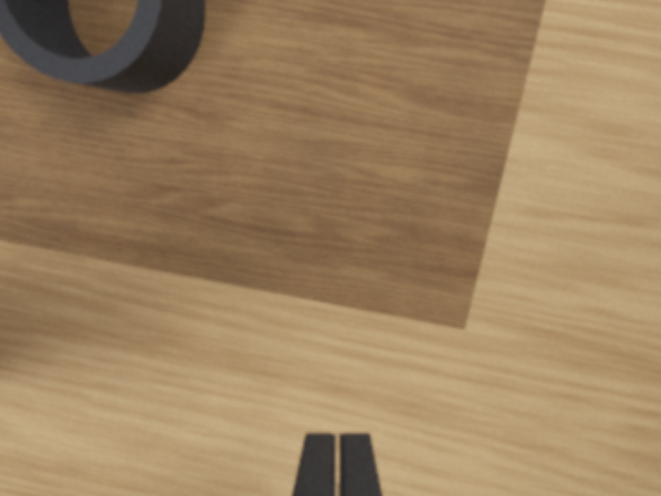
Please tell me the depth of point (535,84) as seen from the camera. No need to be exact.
~24 cm
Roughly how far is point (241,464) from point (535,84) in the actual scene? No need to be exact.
~33 cm
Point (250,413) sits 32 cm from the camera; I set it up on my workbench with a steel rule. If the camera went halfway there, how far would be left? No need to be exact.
16 cm
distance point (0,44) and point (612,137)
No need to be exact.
~38 cm
